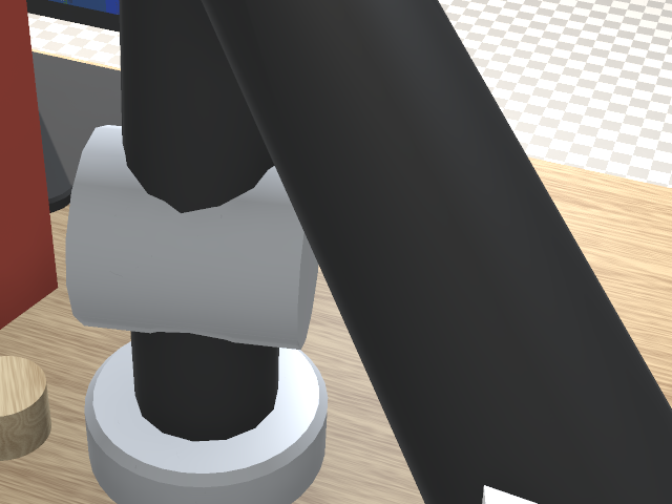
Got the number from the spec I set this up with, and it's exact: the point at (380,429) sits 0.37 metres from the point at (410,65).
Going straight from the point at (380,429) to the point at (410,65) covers 0.37 metres.
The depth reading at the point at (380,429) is 0.73 metres.
